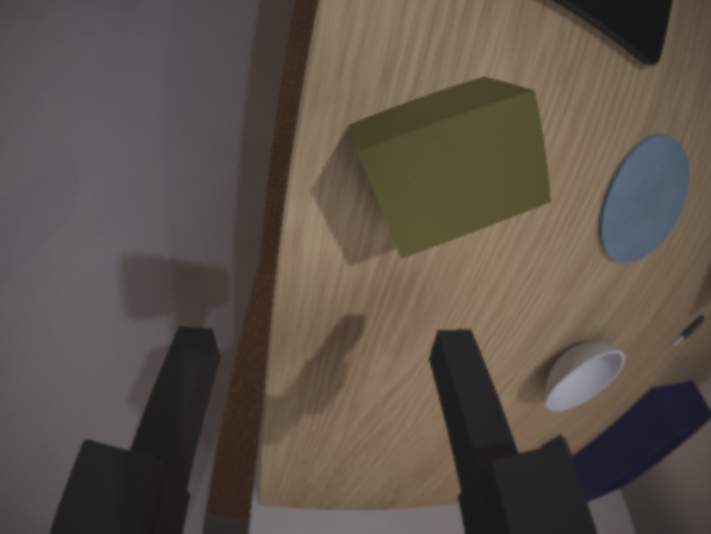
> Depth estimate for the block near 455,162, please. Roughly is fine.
The camera is separated from the block near 455,162 by 11 centimeters.
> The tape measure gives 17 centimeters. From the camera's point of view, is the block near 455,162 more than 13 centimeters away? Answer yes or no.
Yes
